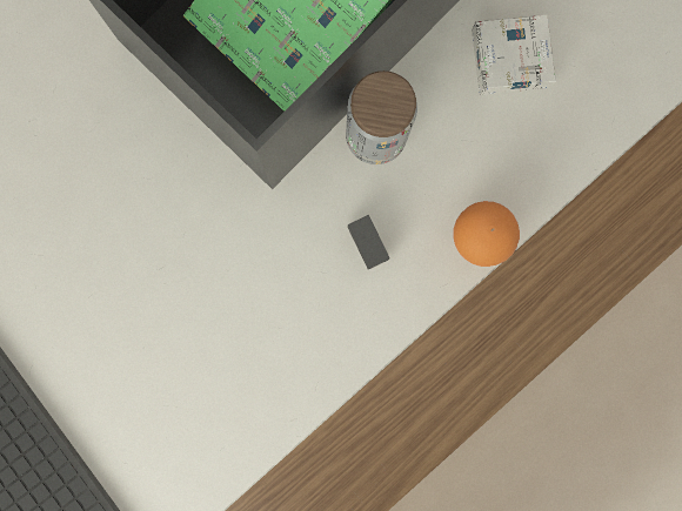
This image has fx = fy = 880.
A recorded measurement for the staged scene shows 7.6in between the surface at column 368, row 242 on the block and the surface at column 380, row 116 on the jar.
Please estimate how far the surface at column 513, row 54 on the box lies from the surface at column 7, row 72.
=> Around 27in
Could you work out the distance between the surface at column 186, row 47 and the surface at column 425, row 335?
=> Around 41.8in
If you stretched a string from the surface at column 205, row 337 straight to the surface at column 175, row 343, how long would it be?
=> Around 1.6in
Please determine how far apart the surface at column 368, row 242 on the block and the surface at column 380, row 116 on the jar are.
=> 7.6in
